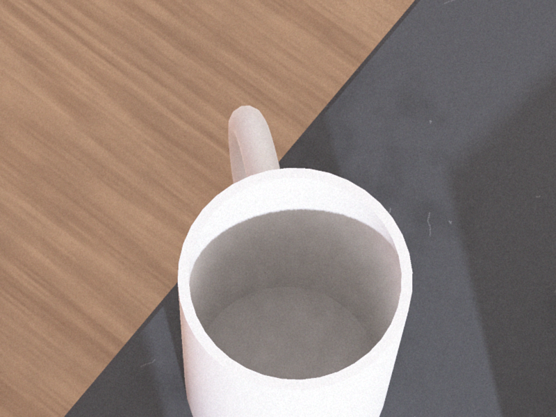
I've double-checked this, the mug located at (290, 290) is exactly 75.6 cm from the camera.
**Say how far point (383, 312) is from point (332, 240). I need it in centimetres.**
3.1 cm.

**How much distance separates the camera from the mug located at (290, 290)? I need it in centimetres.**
75.6 cm.

